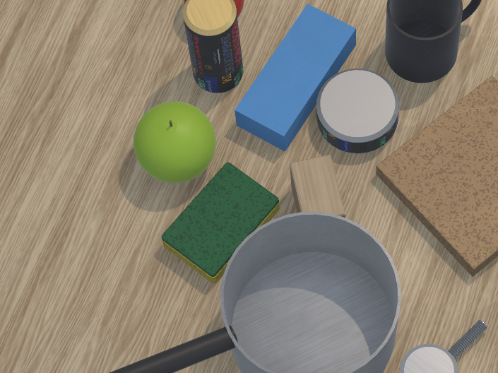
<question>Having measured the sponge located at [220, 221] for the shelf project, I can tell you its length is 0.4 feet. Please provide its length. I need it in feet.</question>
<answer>0.4 feet</answer>
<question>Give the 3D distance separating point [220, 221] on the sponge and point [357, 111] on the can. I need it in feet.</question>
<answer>0.7 feet</answer>
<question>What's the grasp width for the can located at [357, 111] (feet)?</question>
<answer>0.3 feet</answer>
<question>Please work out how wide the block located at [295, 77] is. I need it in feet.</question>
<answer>0.2 feet</answer>
